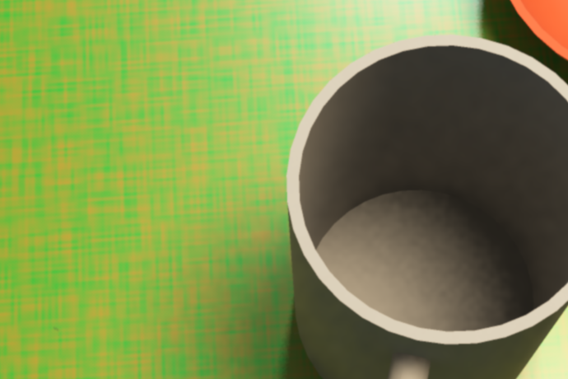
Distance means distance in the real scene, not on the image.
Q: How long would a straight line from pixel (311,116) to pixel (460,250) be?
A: 12.1 cm
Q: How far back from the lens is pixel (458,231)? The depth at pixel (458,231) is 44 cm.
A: 44 cm
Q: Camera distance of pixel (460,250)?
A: 43.8 cm
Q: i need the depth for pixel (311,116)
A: 33.4 cm
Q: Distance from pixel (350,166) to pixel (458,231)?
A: 5.8 cm
